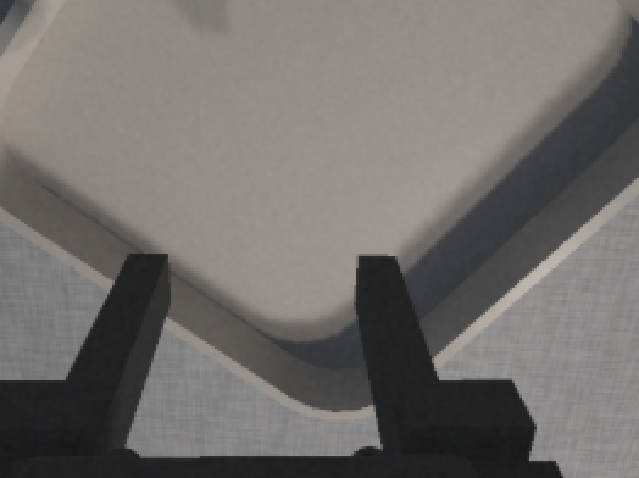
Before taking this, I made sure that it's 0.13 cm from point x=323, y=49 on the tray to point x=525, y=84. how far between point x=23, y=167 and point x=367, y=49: 13.6 cm
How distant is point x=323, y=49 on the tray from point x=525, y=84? It looks closer to 7.2 cm, so I'd double-check that 0.13 cm.
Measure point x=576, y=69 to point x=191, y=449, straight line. 23.6 cm
